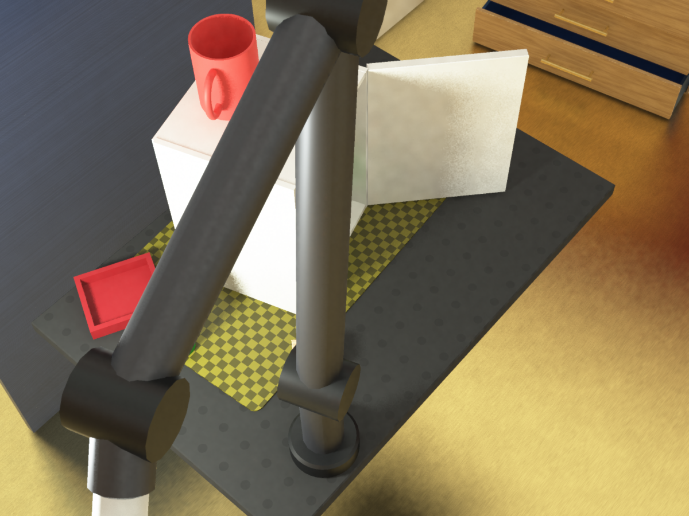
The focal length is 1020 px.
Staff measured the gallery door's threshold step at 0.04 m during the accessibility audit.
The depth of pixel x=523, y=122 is 2.76 m.
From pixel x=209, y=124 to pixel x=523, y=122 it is 1.61 m.
